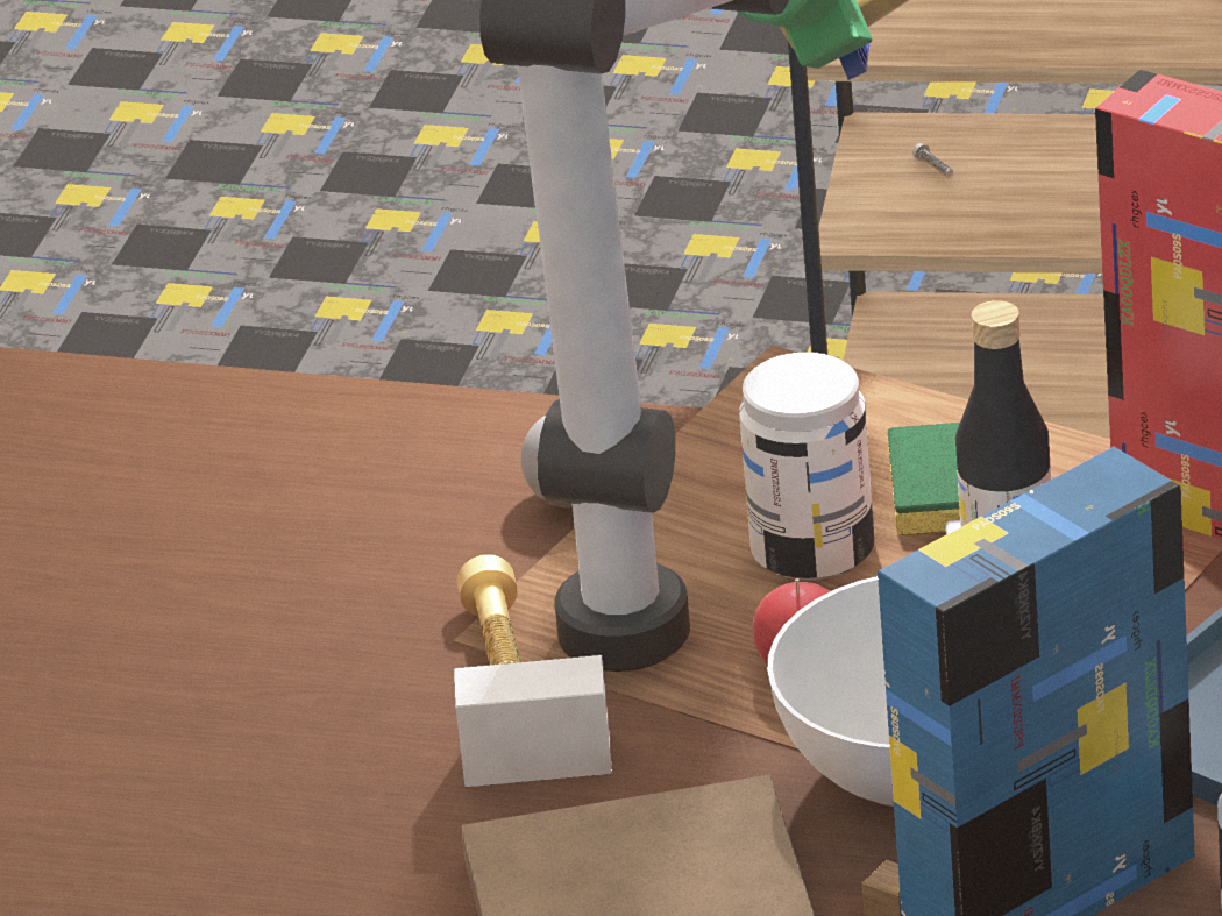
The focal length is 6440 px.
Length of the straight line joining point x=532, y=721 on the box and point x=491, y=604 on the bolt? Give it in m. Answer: about 0.16m
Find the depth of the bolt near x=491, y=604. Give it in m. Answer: about 4.2m
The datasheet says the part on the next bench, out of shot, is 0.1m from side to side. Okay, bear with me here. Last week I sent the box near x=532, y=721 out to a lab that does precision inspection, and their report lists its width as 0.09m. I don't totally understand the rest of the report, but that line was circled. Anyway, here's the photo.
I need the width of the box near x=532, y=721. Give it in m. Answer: 0.09m
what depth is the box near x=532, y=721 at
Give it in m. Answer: about 3.89m
